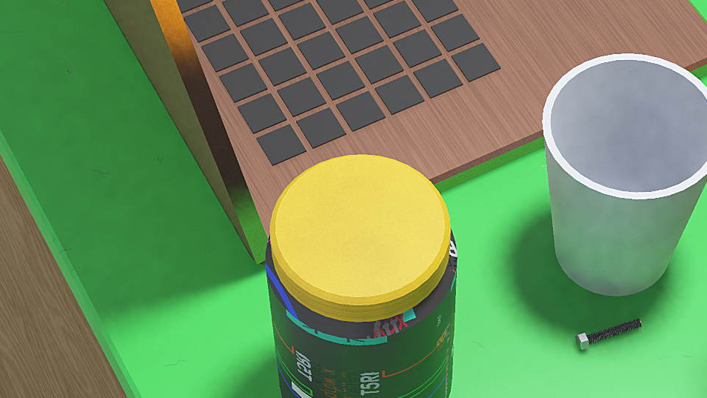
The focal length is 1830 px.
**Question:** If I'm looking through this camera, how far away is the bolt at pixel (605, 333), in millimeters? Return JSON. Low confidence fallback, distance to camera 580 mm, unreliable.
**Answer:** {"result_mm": 732}

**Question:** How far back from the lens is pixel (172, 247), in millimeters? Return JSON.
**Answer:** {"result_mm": 766}

